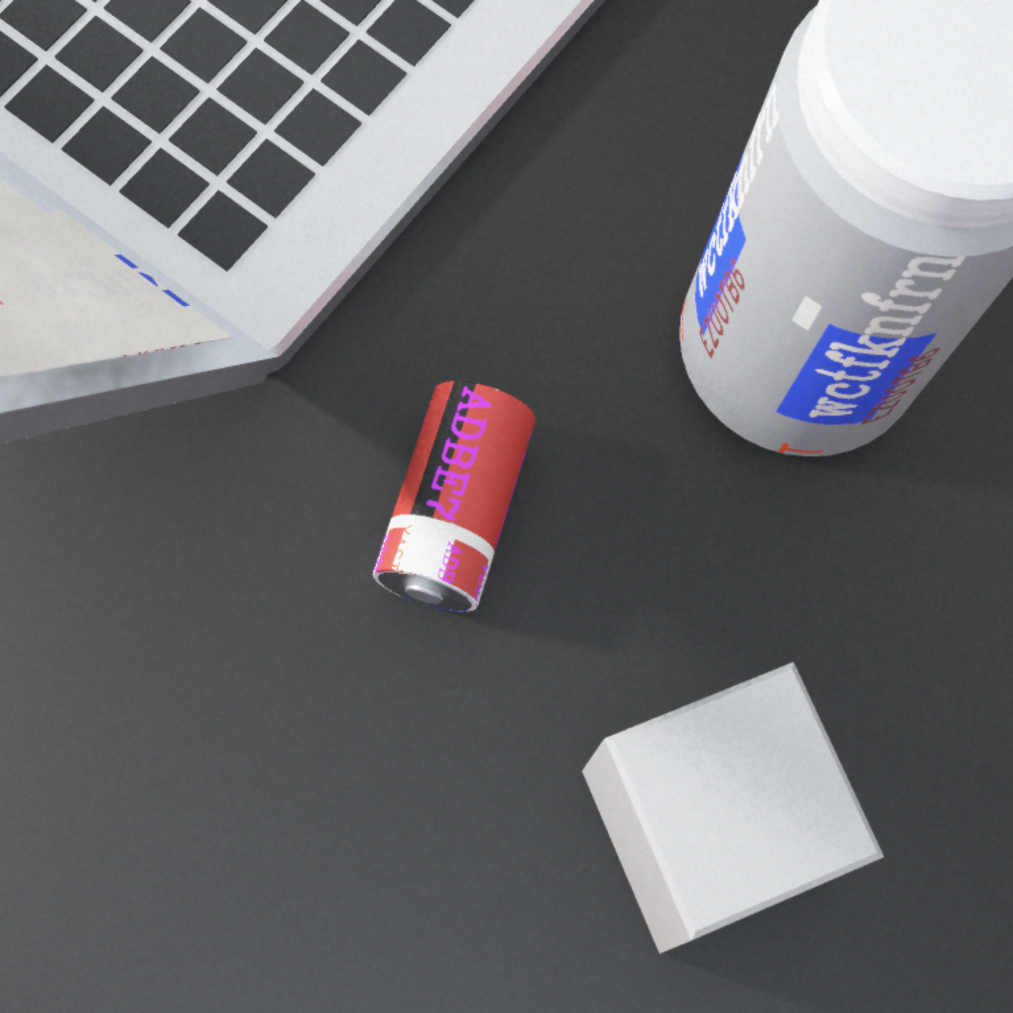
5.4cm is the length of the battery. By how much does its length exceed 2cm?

3.4cm.

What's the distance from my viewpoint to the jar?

32.5cm.

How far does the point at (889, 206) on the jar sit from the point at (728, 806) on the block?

13.1cm.

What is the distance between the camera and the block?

37.1cm.

